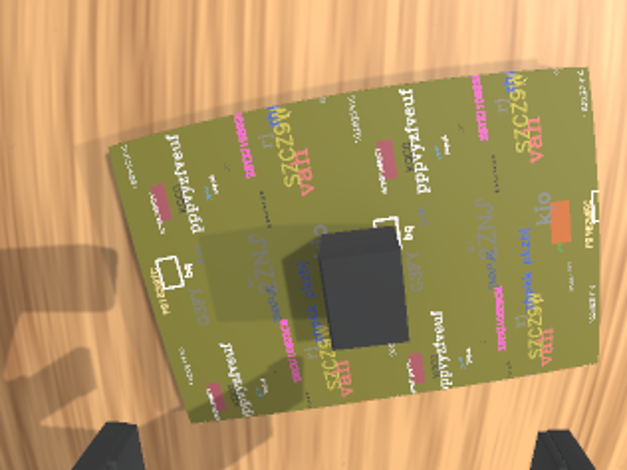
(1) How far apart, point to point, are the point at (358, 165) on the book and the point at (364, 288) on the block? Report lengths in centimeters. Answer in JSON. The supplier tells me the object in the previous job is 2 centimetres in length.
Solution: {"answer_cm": 4.9}
